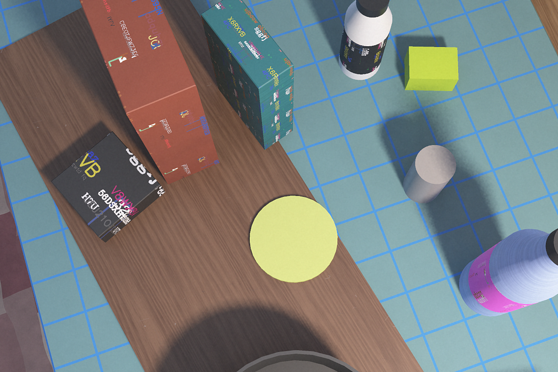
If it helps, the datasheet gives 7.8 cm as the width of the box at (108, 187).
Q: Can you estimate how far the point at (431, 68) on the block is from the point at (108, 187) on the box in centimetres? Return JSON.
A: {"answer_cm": 34.8}
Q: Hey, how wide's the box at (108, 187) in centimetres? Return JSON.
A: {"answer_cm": 7.8}
